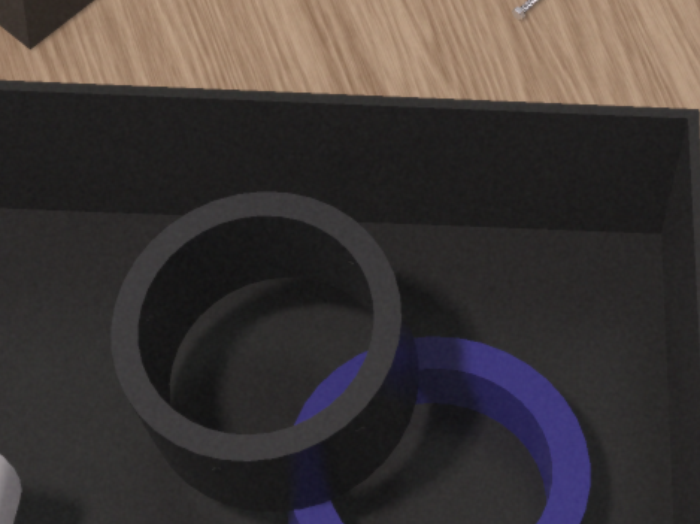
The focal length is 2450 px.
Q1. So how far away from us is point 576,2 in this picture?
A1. Along the camera's viewing axis, point 576,2 is 0.953 m out.

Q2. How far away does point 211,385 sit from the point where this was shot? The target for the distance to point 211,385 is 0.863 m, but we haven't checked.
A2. The camera sees point 211,385 at a depth of 0.854 m.

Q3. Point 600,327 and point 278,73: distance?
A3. Point 600,327 and point 278,73 are 0.162 m apart.

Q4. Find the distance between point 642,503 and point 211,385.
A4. Straight-line distance, point 642,503 to point 211,385: 0.155 m.

